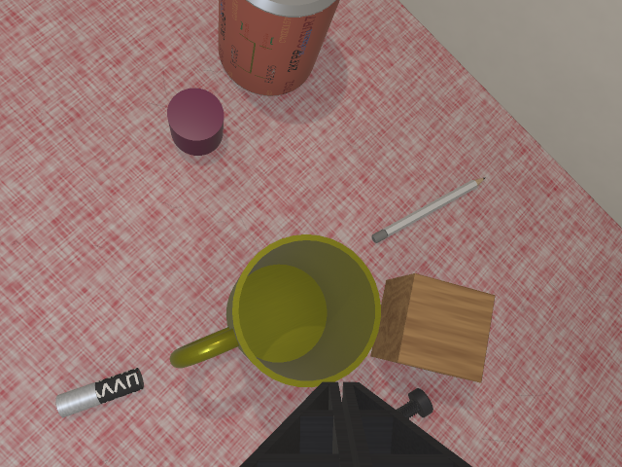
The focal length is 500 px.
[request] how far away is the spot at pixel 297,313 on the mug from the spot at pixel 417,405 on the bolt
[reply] 10.4 centimeters
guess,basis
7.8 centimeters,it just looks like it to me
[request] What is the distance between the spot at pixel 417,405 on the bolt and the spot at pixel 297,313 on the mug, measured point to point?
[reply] 10.4 centimeters
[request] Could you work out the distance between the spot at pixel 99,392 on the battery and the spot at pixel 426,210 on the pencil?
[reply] 25.8 centimeters
